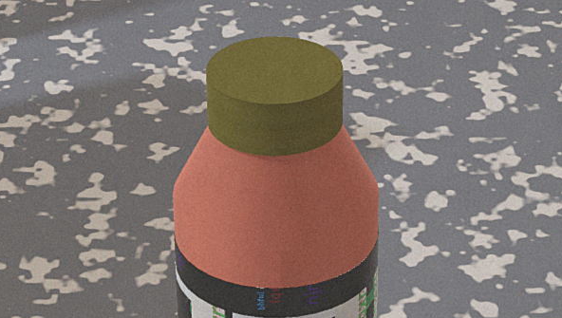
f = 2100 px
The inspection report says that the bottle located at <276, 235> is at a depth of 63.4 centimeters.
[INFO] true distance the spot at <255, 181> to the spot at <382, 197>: 21.4 centimeters
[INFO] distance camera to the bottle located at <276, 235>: 63.4 centimeters
